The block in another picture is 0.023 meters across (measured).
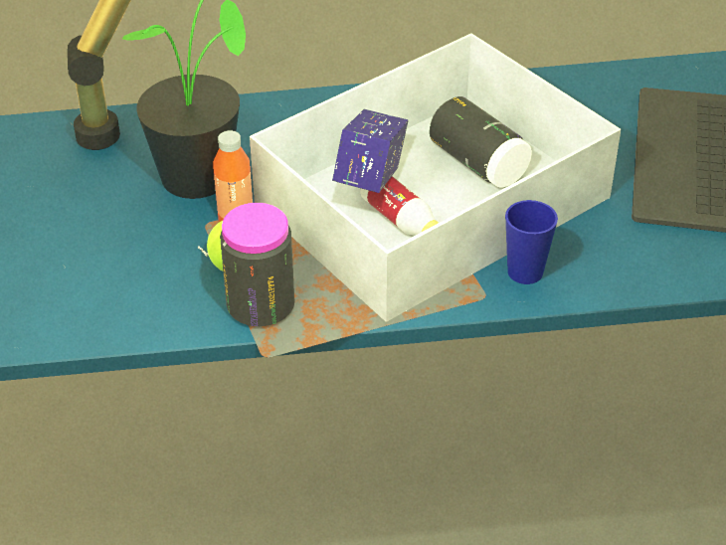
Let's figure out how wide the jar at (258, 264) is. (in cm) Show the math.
Distance from the camera: about 166.6 cm
Endpoints: (223, 267), (291, 261)
Apparent span = sqrt((291 - 223)^2 + (267 - 261)^2) = 68 px
Focal length: about 1330 px
Physical span = distance from the camera * apparent span / focal length = 166.6 * 68 / 1330 = 8.5 cm
